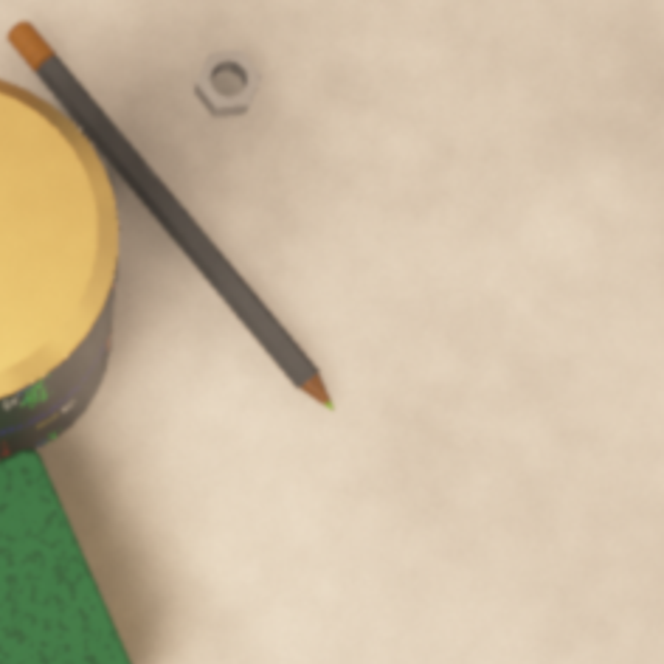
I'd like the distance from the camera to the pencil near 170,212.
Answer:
390 millimeters.
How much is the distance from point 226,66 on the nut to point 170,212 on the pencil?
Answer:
46 millimeters.
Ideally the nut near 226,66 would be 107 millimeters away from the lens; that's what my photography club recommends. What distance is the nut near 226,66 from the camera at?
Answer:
403 millimeters.
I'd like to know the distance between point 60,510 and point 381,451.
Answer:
94 millimeters.
